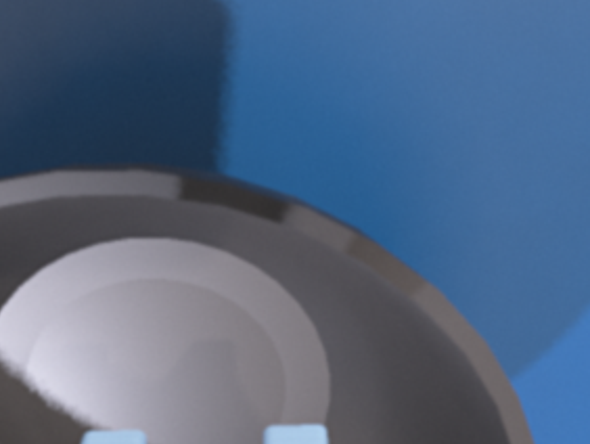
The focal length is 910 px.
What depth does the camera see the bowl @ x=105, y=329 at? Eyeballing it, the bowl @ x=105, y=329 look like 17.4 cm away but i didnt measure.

15.6 cm

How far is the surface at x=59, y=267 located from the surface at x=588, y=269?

9 cm

